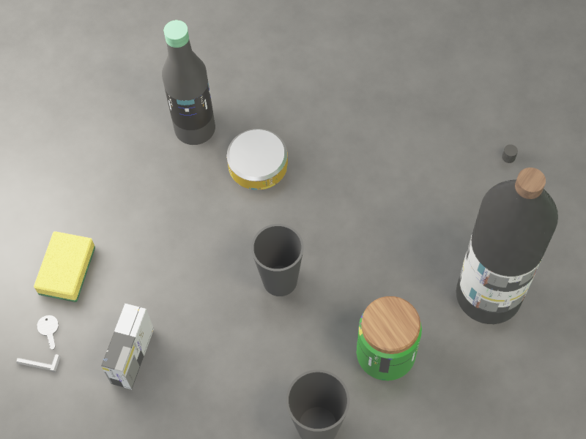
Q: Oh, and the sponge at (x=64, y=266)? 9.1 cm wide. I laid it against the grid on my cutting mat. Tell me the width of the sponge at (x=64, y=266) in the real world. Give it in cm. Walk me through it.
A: Physical span ≈ 9.1 cm (your figure)
No estimate is needed, so the answer is 9.1 cm.
